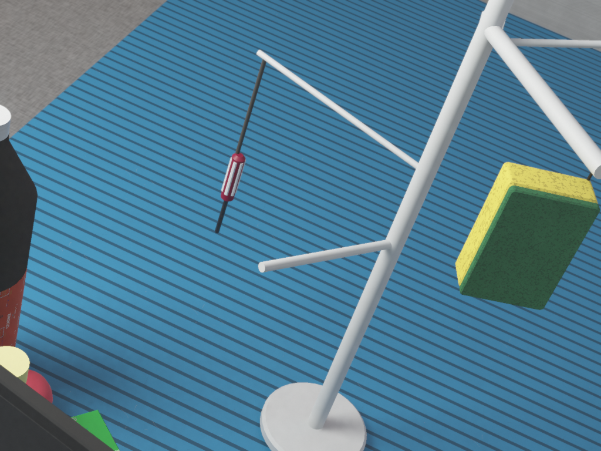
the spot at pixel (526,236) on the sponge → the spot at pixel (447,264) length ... 0.68 m
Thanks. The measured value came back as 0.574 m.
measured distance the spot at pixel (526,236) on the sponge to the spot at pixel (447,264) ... 0.574 m
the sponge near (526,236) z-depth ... 0.571 m
